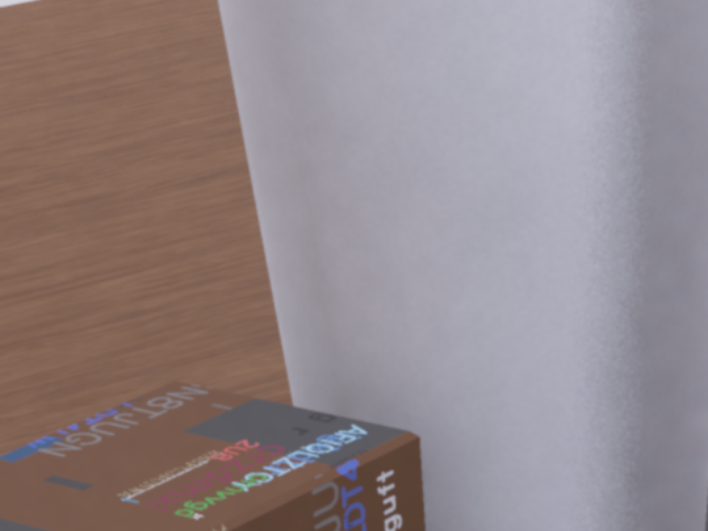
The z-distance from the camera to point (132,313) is 3484 millimetres.
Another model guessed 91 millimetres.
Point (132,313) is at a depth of 3484 millimetres.
